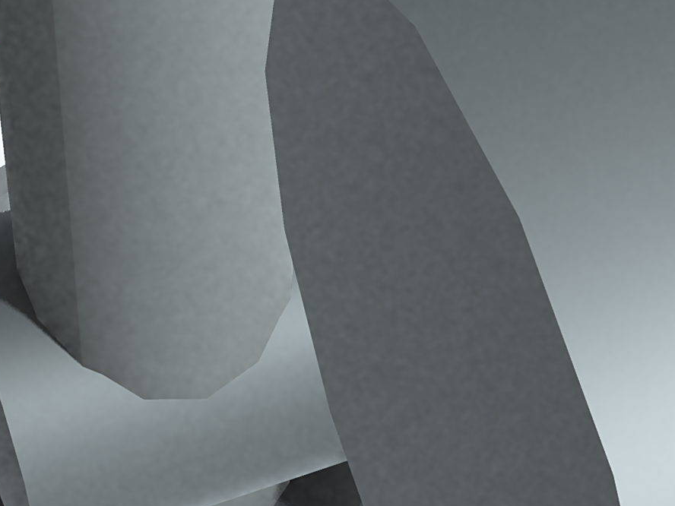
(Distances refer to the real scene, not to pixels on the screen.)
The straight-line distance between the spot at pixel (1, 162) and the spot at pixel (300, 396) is 124 mm.
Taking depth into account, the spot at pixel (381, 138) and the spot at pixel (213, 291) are 467 mm apart.
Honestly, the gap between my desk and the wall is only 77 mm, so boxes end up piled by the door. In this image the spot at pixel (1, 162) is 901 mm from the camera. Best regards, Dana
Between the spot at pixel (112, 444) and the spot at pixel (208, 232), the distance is 95 mm.
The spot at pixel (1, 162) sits 901 mm from the camera.
